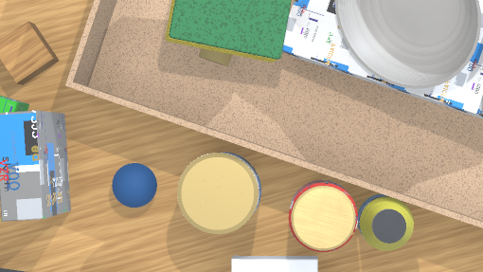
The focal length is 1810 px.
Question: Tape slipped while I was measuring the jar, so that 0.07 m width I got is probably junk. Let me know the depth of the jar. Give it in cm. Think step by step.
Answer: Physical span ≈ 6.0 cm
Endpoints: (289, 216), (357, 216)
Apparent span = 357 − 289 = 68 px
Depth = focal length × physical span ÷ apparent span = 1810 × 6.0 ÷ 68 = 159.7 cm
